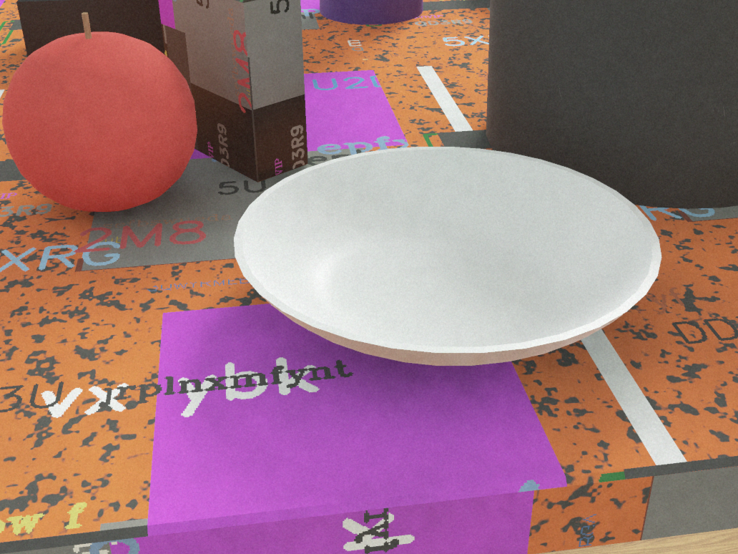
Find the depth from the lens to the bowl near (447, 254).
365 millimeters
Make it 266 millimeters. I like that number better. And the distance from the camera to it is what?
365 millimeters
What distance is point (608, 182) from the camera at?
408 millimeters
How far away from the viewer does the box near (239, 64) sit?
407 millimeters
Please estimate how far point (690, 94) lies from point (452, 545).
216 millimeters
